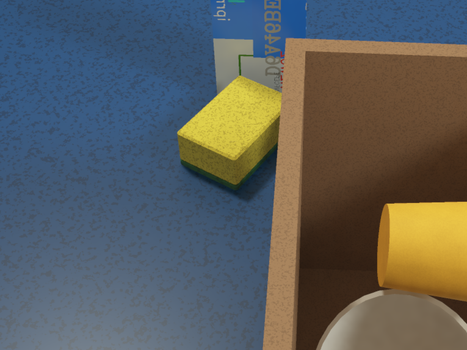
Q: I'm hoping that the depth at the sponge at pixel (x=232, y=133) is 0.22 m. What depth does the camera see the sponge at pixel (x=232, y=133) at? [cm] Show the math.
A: Physical size ≈ 10.3 cm
Endpoints: (197, 171), (274, 90)
Size in pixels = √((274 - 197)² + (171 - 90)²) = 112 px
Focal length ≈ 830 px
Depth = focal length × physical size / size in pixels = 830 × 10.3 / 112 = 76.3 cm
